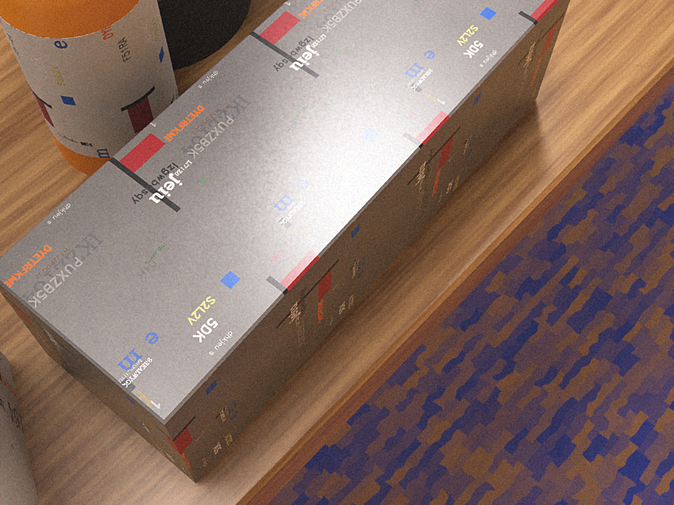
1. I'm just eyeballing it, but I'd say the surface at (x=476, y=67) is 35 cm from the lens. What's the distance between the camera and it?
29 cm
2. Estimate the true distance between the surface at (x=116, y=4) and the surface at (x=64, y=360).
11 cm
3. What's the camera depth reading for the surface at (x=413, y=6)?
30 cm
